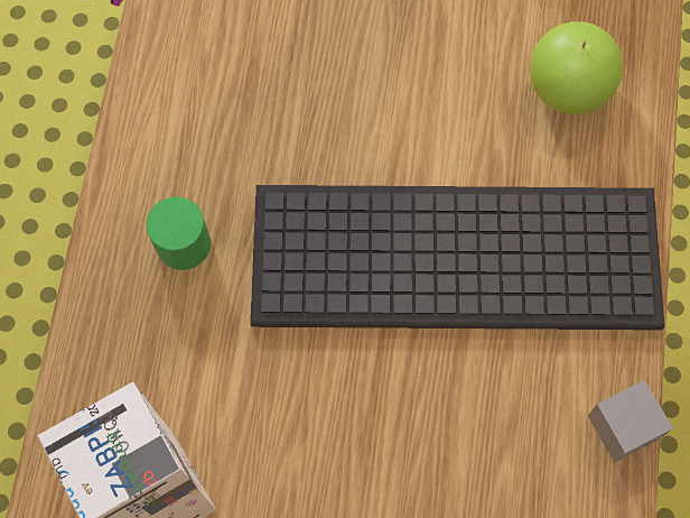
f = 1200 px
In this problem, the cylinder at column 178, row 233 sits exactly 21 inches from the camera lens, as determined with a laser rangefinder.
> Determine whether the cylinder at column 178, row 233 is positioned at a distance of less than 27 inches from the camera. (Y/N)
Y
